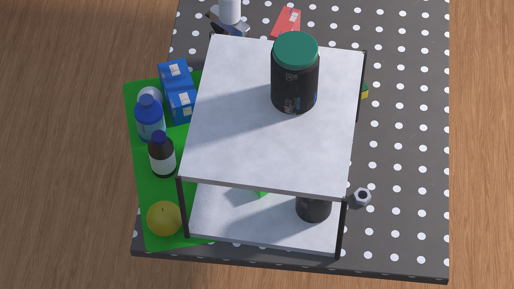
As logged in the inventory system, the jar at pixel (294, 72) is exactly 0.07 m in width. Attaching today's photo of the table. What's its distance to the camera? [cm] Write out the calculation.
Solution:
Actual size = 7.0 cm (as stated)
Edge pixels: (270, 72), (318, 72)
Size in the image = 318 - 270 = 48 px
Focal length ≈ 970 px
Distance from the camera = focal length * actual size / size in the image = 970 * 7.0 / 48 = 141.5 cm
